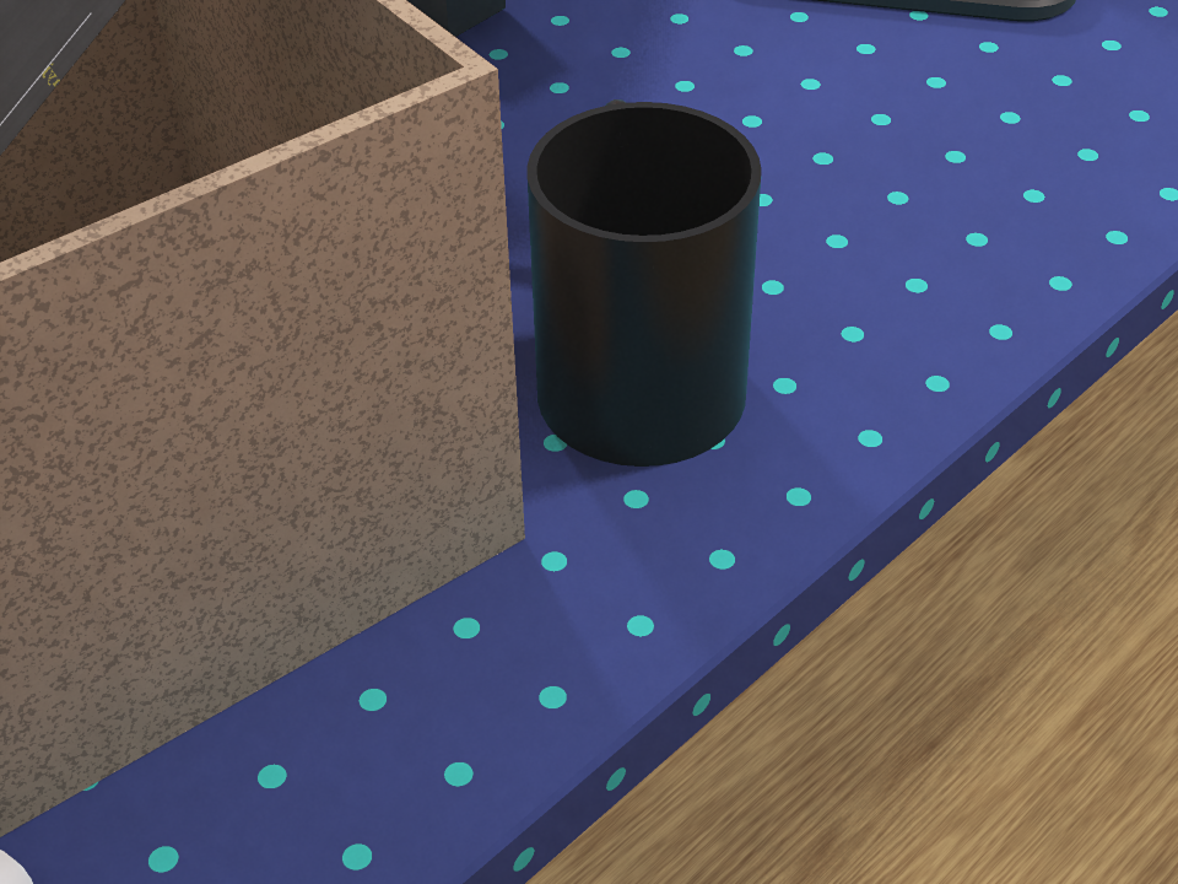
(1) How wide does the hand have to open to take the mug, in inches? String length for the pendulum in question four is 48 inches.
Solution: 2.7
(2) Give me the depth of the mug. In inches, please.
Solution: 20.5
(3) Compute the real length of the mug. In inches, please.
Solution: 4.5
